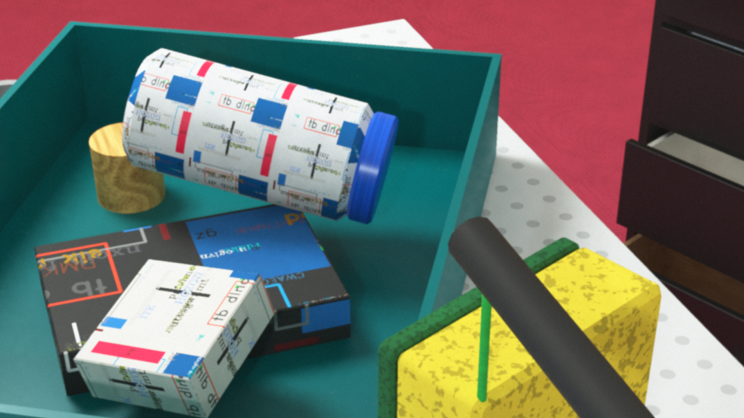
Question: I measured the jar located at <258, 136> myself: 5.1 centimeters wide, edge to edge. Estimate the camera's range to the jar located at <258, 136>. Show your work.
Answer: Actual size ≈ 5.1 cm, as given
Endpoints: (241, 194), (273, 78)
Apparent size = √((273 − 241)² + (194 − 78)²) = 120 px
Focal length ≈ 1340 px
Depth = focal length × actual size ÷ apparent size = 1340 × 5.1 ÷ 120 = 56.9 cm
